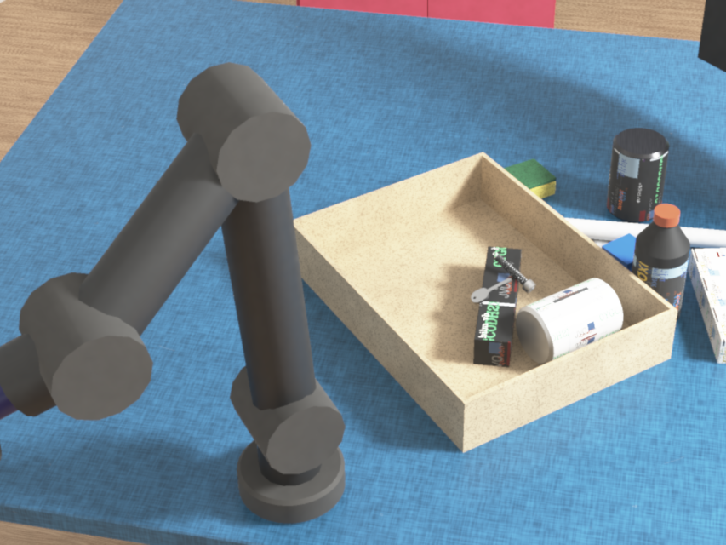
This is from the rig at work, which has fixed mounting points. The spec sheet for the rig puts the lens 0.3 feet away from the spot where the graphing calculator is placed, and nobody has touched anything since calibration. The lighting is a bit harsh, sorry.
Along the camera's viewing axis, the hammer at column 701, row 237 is 6.1 feet out.
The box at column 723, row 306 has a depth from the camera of 5.6 feet.
